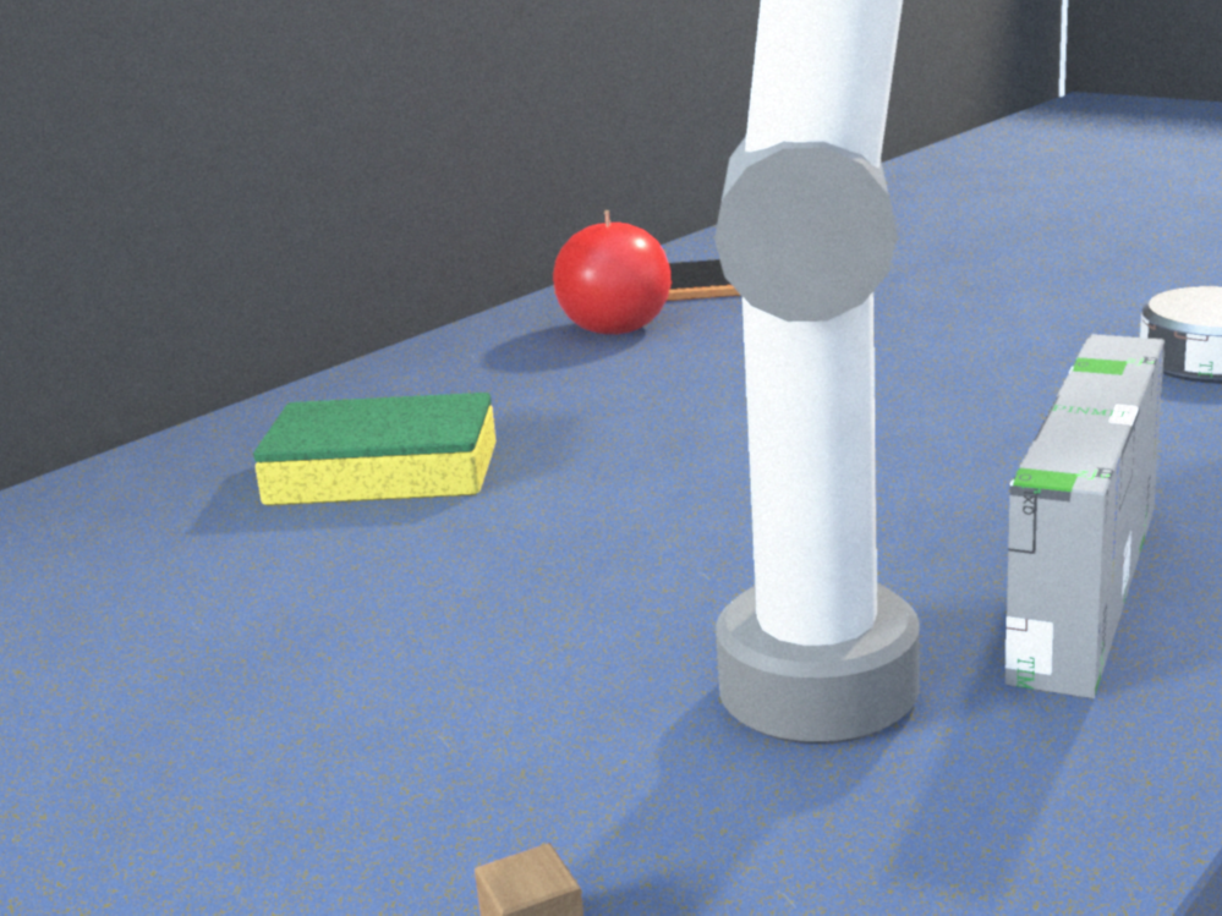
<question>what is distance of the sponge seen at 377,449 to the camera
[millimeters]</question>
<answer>788 mm</answer>
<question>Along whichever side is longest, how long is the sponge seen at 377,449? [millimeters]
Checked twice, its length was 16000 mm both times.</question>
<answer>I think there's been a mix-up: it looks like 124 mm, not 16000 mm.</answer>
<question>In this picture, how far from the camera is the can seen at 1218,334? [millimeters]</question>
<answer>878 mm</answer>
